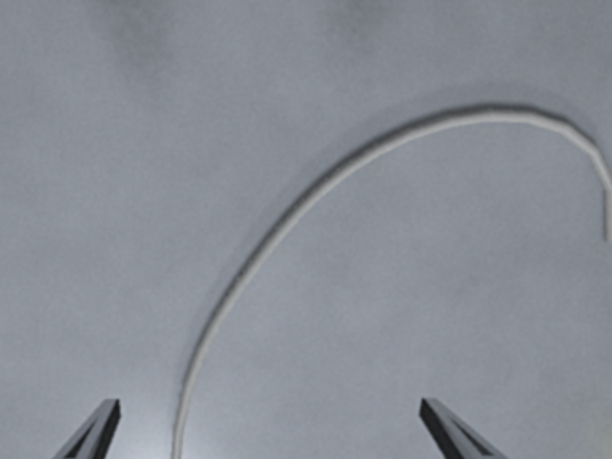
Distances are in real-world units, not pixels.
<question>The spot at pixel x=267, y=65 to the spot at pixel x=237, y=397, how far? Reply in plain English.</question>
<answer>From the spot at pixel x=267, y=65 to the spot at pixel x=237, y=397 it is 16.4 cm.</answer>
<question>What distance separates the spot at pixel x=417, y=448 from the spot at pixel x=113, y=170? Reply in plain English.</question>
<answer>A straight line from the spot at pixel x=417, y=448 to the spot at pixel x=113, y=170 would be 22.7 cm long.</answer>
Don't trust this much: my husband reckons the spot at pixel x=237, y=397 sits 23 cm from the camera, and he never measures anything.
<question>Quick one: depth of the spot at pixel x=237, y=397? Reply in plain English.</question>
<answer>The spot at pixel x=237, y=397 has a depth from the camera of 22.9 cm.</answer>
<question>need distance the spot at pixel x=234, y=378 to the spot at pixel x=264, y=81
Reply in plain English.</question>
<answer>The distance from the spot at pixel x=234, y=378 to the spot at pixel x=264, y=81 is 14.6 cm.</answer>
